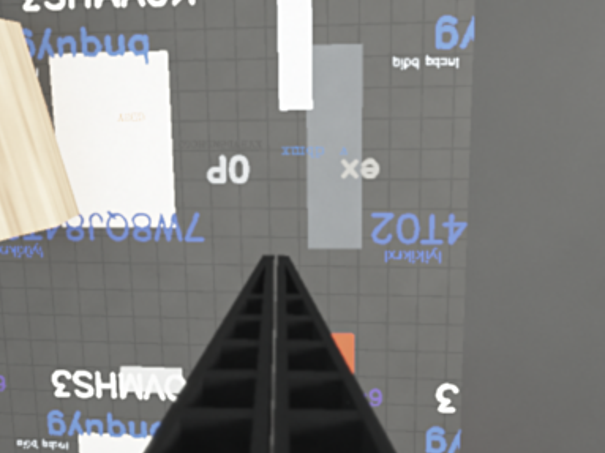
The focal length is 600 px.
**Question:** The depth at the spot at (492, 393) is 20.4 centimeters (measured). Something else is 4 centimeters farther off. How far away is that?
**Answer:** 24.4 centimeters

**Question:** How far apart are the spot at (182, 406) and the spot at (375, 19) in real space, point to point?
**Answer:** Approx. 14.2 centimeters

